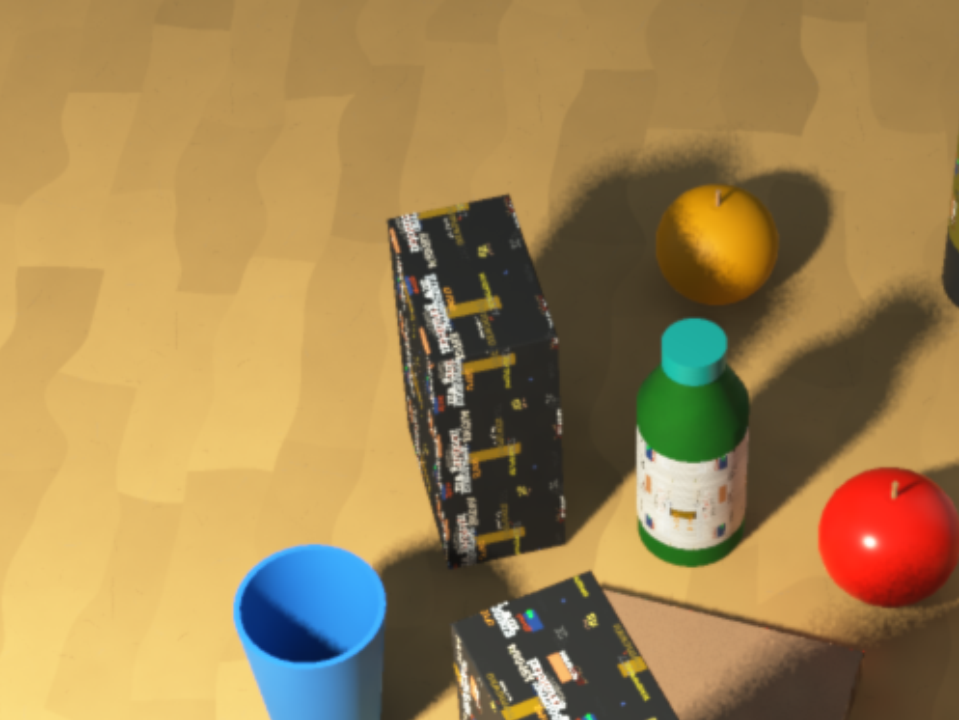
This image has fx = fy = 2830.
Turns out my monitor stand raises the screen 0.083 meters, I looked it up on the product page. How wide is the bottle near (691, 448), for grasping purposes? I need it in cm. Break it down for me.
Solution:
Distance ≈ 134.0 cm
Opposite edges: (637, 443), (747, 443)
Apparent span = 747 - 637 = 110 px
Real span = distance · apparent span / focal length = 134.0 · 110 / 2830 = 5.2 cm
